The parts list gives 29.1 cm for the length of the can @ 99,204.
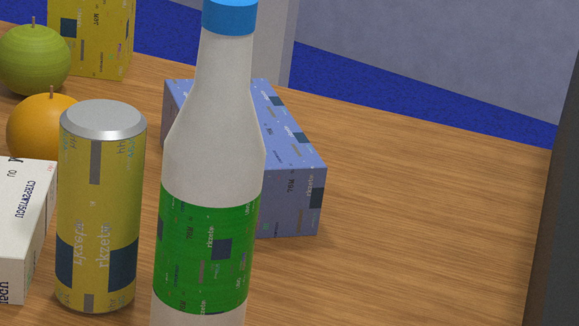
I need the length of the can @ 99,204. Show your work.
Real span ≈ 29.1 cm (from the question)
So the length is 29.1 cm.
